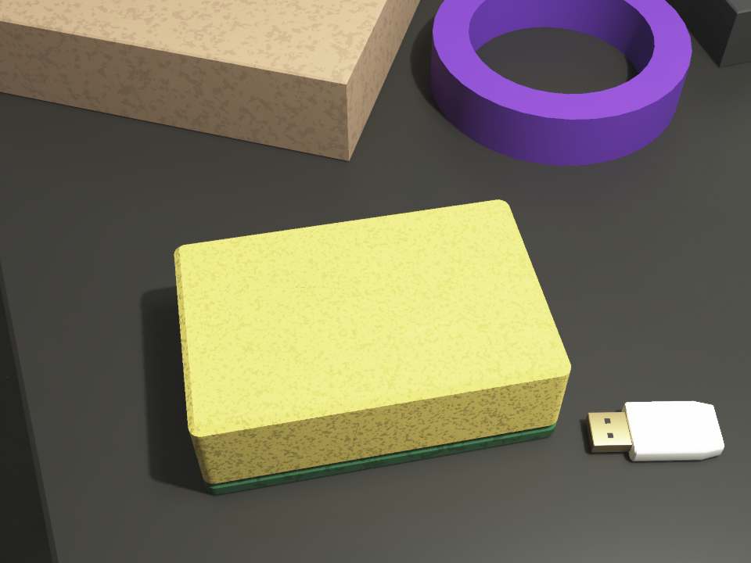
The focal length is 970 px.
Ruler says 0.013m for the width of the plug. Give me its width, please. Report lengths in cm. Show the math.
Real size = 1.3 cm (your figure)
No estimate is needed, so the answer is 1.3 cm.
